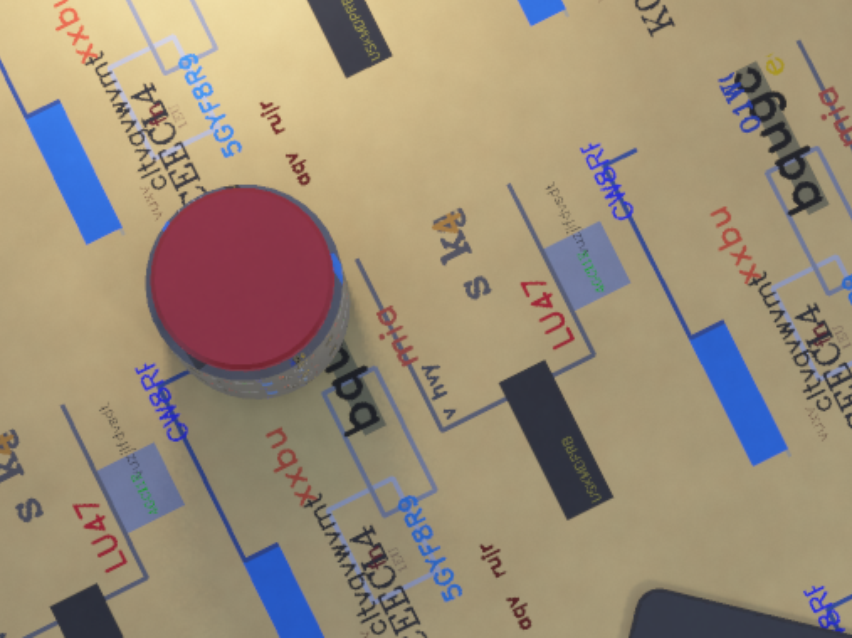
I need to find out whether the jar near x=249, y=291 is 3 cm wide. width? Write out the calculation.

Depth: about 218.4 cm
Endpoints: (155, 323), (340, 261)
Span in pixels = sqrt((340 - 155)^2 + (323 - 261)^2) = 195 px
Focal length: about 5030 px
Real span = depth * span in pixels / focal length = 218.4 * 195 / 5030 = 8.5 cm
